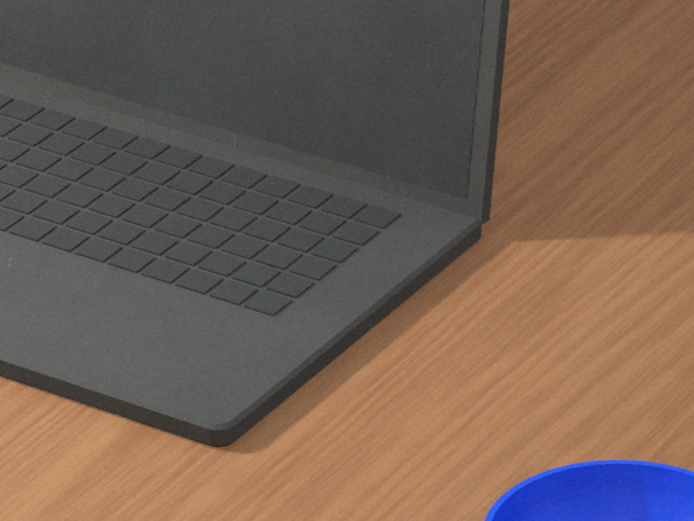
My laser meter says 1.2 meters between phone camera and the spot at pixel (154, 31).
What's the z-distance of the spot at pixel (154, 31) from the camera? The stated value is 1.2 meters.
